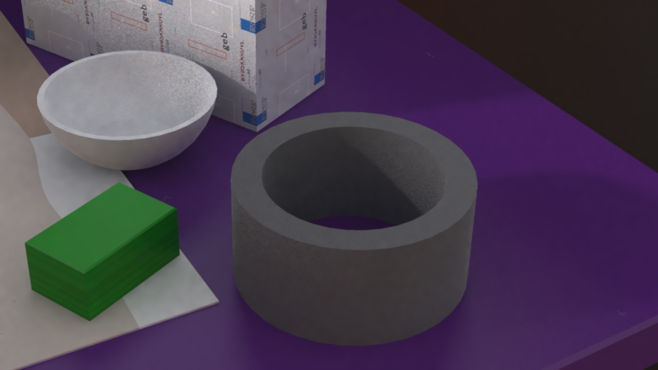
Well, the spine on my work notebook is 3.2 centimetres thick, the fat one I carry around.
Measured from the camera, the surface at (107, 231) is 49.7 centimetres away.
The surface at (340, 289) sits 46.8 centimetres from the camera.
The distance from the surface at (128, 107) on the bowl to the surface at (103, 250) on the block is 14.4 centimetres.
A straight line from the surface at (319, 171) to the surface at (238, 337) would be 9.1 centimetres long.
